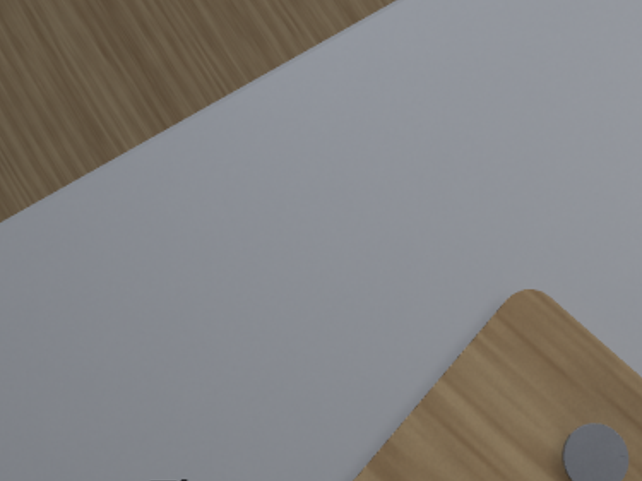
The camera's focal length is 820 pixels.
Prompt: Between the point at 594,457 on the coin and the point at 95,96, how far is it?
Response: Roughly 0.955 m

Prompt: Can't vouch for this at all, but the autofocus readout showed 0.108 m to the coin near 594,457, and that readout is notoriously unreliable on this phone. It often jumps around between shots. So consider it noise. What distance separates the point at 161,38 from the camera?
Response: Roughly 1.081 m

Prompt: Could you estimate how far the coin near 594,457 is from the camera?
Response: Roughly 0.215 m

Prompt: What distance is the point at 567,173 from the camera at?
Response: Roughly 0.233 m

